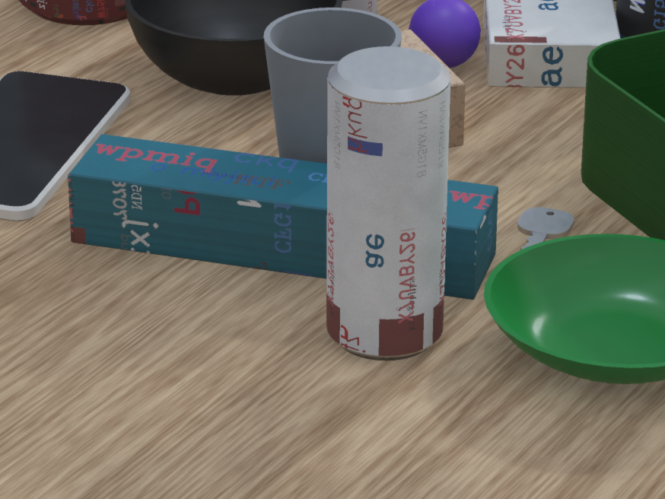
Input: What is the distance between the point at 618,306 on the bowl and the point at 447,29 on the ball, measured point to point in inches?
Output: 10.6 inches
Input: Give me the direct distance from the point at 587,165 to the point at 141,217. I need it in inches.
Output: 9.1 inches
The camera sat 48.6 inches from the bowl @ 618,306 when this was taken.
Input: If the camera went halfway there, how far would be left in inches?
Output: 24.3 inches
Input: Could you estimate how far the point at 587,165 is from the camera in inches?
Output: 53.1 inches
